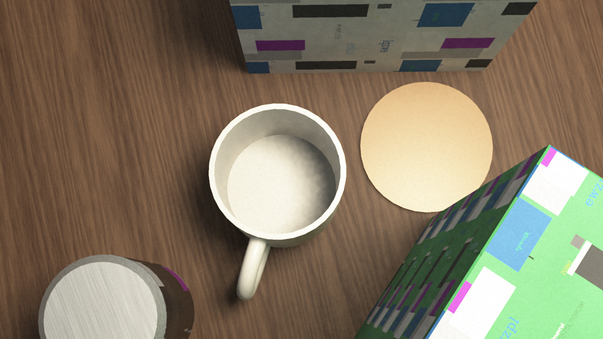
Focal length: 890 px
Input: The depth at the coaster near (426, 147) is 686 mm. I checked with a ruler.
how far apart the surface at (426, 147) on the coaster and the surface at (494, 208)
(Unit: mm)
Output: 303
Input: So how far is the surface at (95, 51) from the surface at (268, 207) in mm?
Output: 187
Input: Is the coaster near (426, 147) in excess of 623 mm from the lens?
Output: yes
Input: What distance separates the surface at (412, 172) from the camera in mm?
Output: 683
